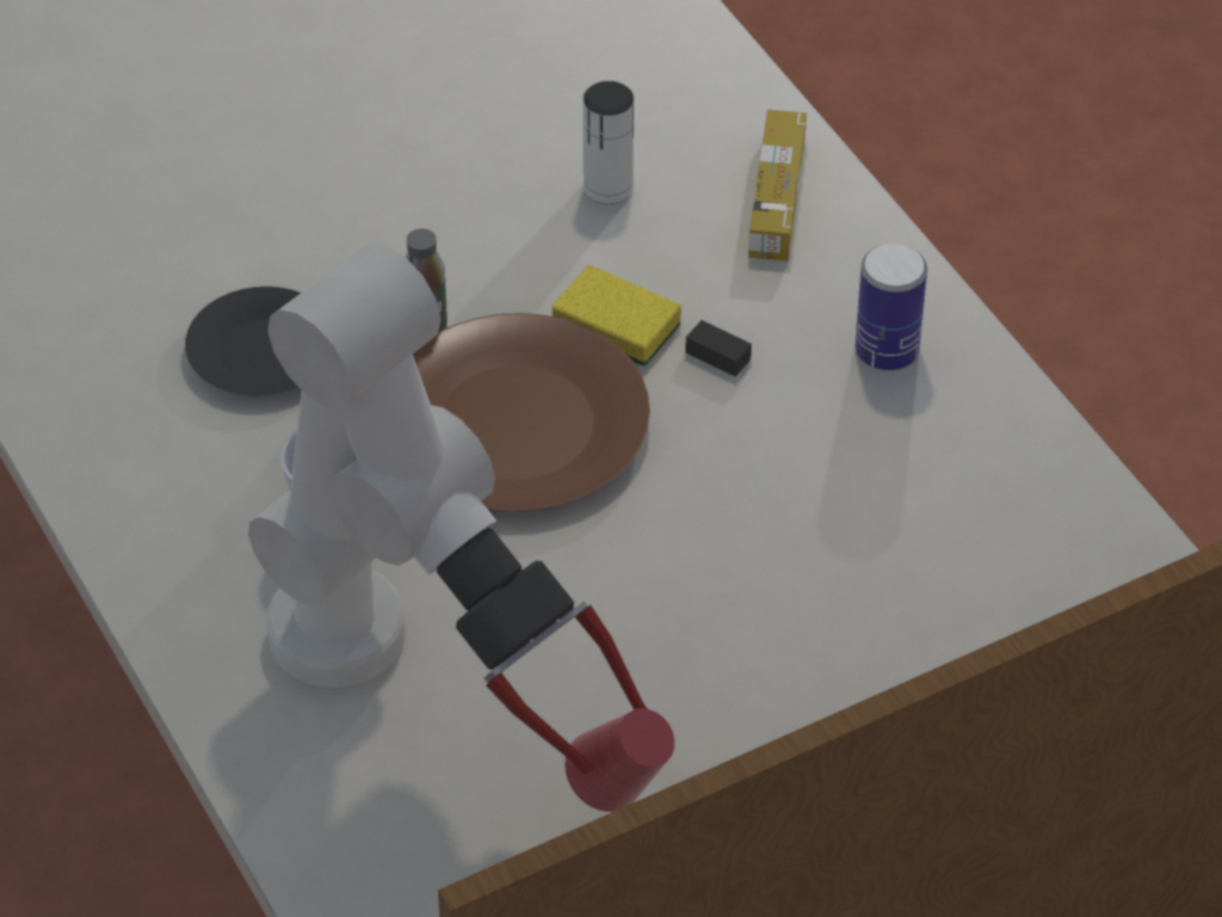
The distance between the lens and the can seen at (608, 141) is 3.56 m.
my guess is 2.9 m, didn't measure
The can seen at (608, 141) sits 3.56 m from the camera.
